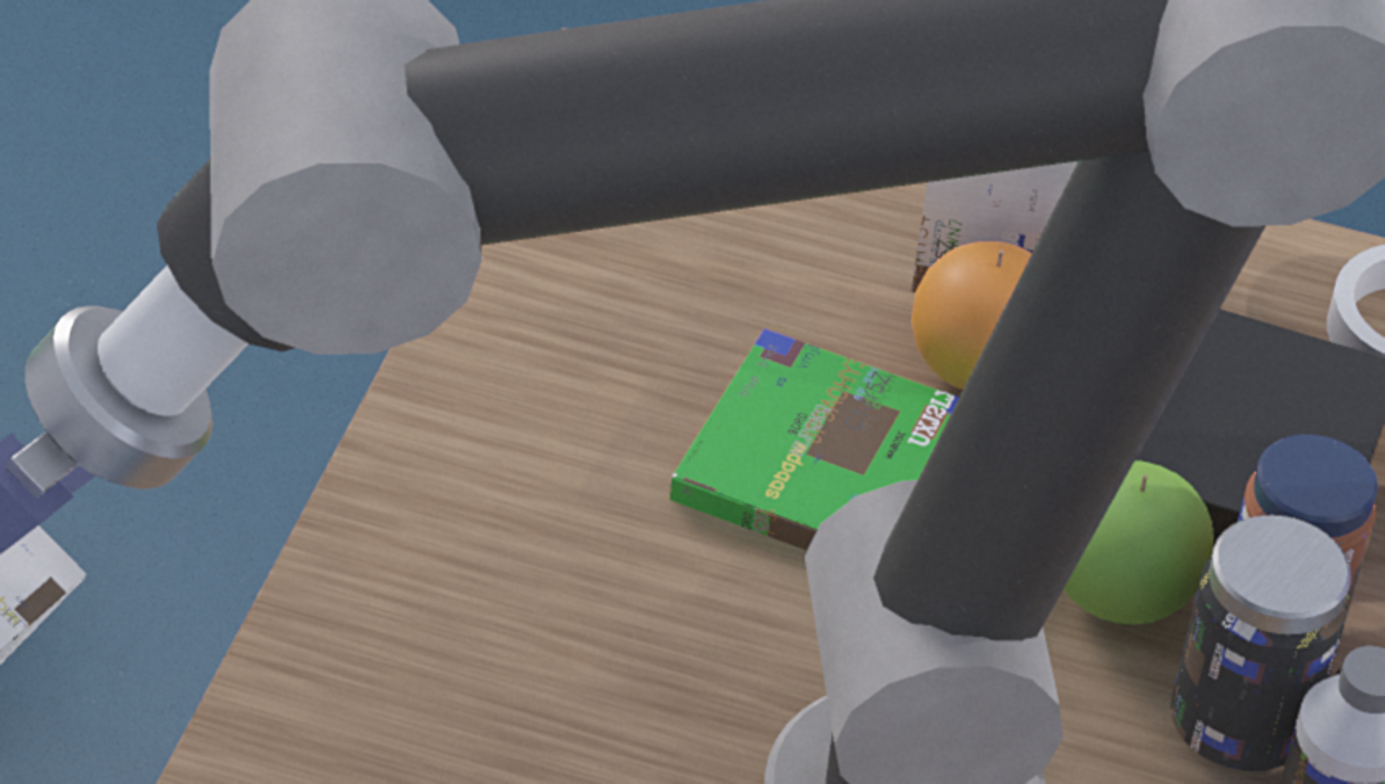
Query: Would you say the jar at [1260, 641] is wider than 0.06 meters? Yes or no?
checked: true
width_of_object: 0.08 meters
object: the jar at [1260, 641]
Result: yes
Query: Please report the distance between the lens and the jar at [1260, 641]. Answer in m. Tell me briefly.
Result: That's 2.03 meters.
